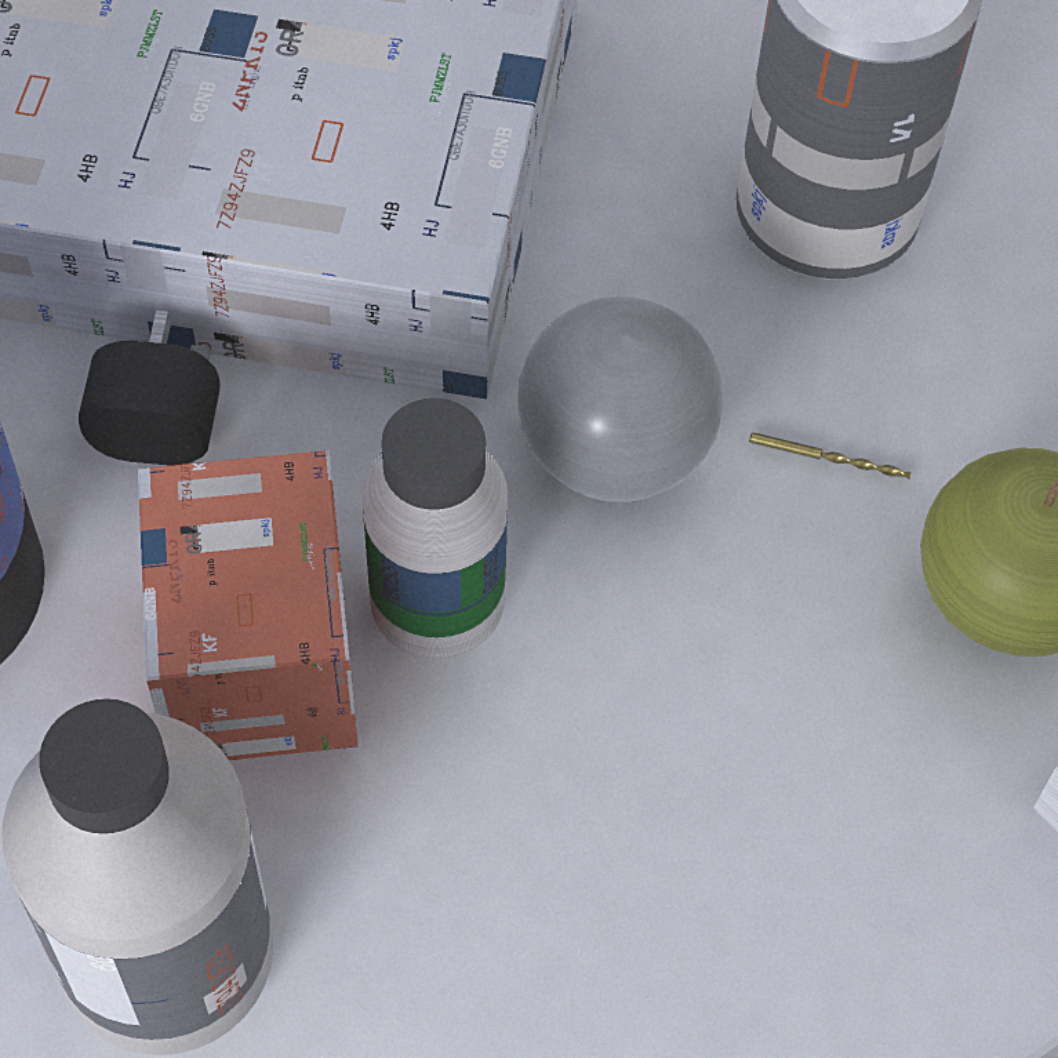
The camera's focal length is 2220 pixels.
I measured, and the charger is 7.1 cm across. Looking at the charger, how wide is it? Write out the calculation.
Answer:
True size = 7.1 cm (given)
So the width is 7.1 cm.
